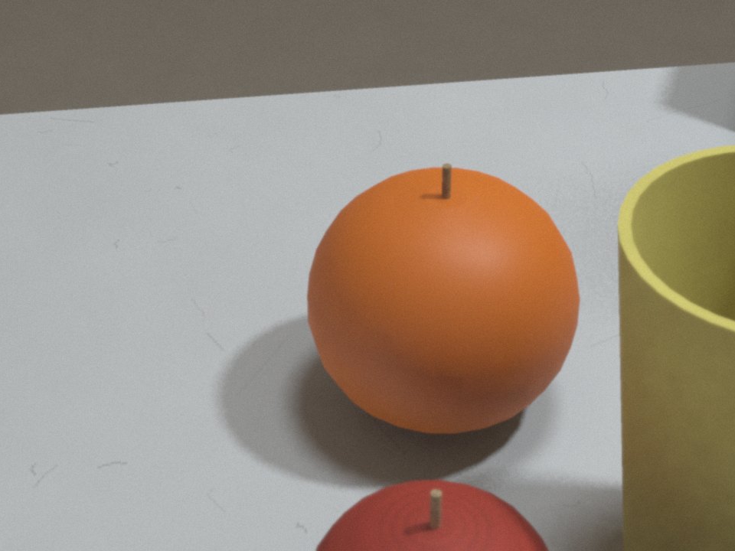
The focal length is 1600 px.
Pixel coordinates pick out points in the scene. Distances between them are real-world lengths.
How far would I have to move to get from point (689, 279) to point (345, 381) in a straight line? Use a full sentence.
Taking depth into account, point (689, 279) and point (345, 381) are 102 mm apart.
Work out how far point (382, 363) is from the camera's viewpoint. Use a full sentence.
The z-distance from the camera to point (382, 363) is 433 mm.
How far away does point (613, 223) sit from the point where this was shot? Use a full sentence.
Point (613, 223) has a depth from the camera of 556 mm.
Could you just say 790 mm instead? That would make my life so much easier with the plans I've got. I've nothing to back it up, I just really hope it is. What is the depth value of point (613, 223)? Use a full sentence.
The camera is separated from point (613, 223) by 556 mm.
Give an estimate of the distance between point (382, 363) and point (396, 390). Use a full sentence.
A string stretched from point (382, 363) to point (396, 390) would measure 9 mm.
